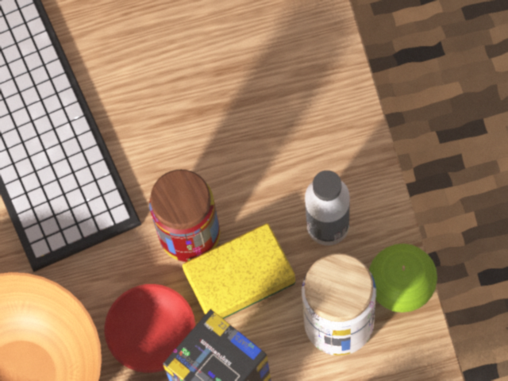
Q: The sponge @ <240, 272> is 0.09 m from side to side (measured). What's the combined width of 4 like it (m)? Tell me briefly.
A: That would be 0.36 m.
